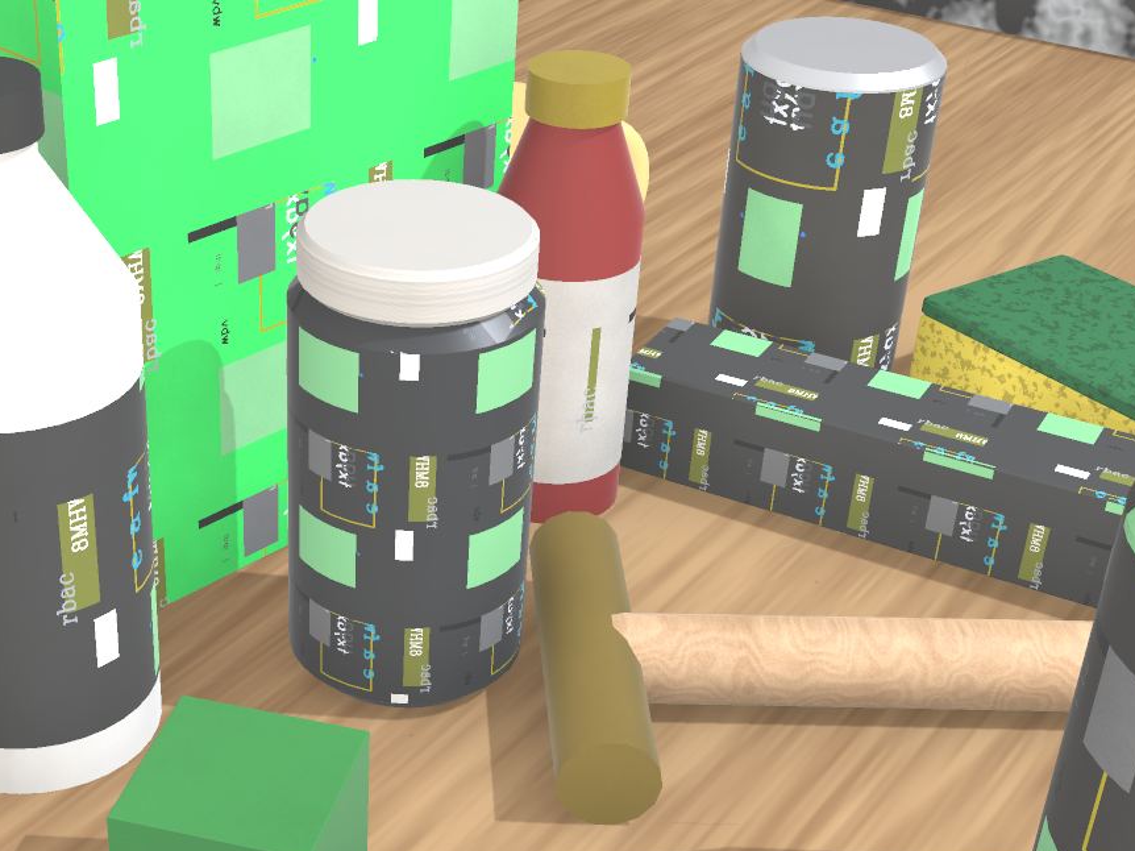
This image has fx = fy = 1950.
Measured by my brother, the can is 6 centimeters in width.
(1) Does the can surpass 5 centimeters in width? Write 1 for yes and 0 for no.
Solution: 1
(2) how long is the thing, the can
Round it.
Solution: approx. 10 centimeters
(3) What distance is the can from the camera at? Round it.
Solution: approx. 59 centimeters
